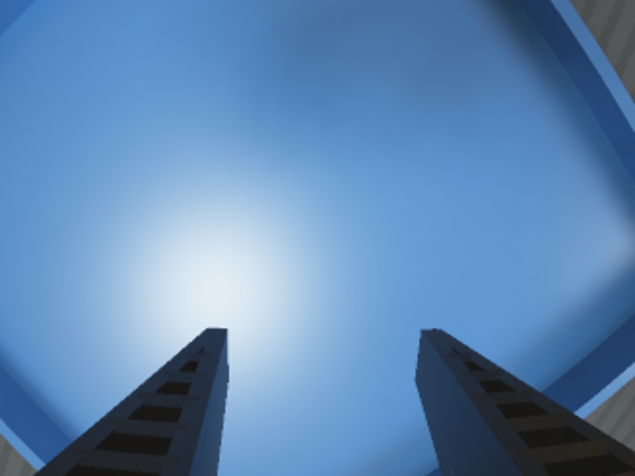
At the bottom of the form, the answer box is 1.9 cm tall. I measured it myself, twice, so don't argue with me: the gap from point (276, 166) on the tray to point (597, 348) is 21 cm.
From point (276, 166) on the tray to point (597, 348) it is 21 cm.
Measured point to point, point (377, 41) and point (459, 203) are 8.9 cm apart.
